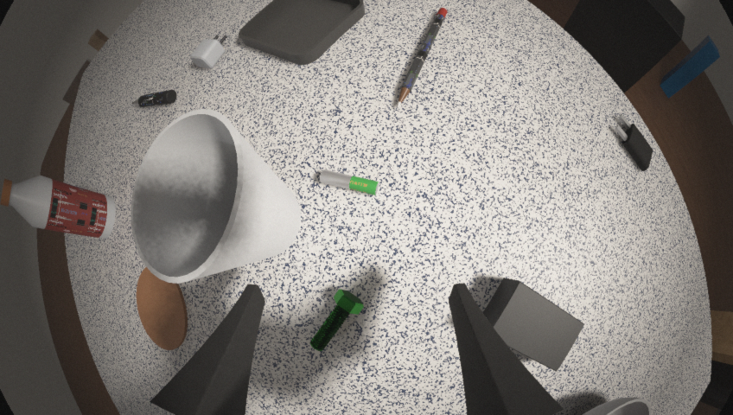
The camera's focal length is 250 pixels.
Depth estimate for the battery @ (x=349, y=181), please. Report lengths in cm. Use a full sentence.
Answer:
Relative to the camera, the battery @ (x=349, y=181) sits at a depth of 18.5 cm.
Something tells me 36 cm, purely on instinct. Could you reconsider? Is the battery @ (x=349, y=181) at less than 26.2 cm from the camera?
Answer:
yes
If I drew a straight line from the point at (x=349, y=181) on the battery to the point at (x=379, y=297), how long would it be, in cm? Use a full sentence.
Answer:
The segment joining the point at (x=349, y=181) on the battery and the point at (x=379, y=297) has a length of 8.7 cm.
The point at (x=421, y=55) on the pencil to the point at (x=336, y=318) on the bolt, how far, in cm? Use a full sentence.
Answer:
A string stretched from the point at (x=421, y=55) on the pencil to the point at (x=336, y=318) on the bolt would measure 23 cm.
